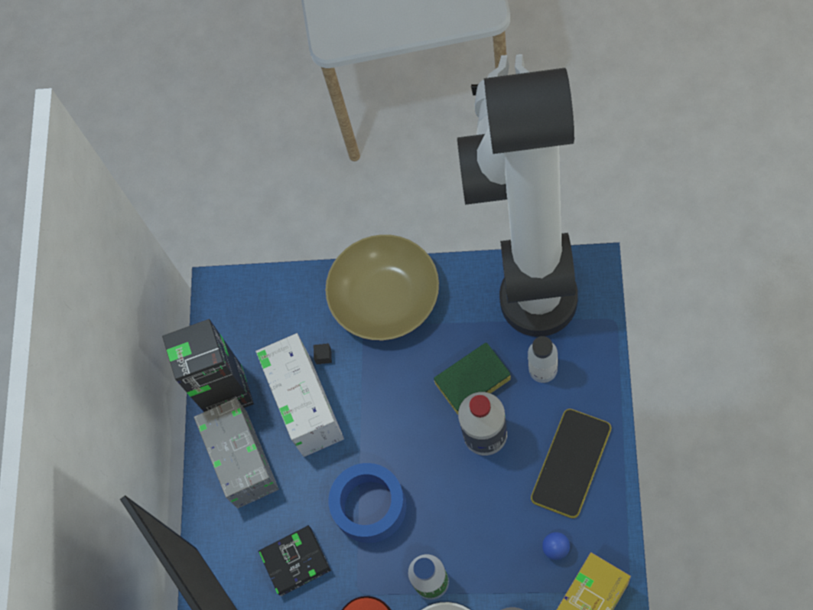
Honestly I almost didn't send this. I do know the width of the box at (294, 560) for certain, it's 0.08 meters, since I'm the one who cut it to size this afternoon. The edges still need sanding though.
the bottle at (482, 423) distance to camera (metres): 1.77
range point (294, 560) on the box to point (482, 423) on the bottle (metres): 0.33
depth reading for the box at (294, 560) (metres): 1.83
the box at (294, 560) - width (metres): 0.08
